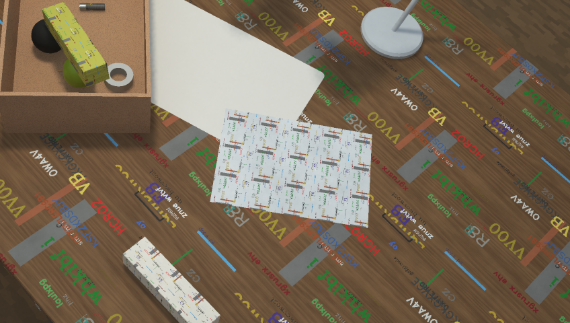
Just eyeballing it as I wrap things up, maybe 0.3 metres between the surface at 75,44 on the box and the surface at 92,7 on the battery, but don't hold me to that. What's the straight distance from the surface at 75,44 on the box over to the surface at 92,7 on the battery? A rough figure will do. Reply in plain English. I get 0.2 metres.
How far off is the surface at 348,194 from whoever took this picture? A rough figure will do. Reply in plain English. It's about 1.5 metres away.
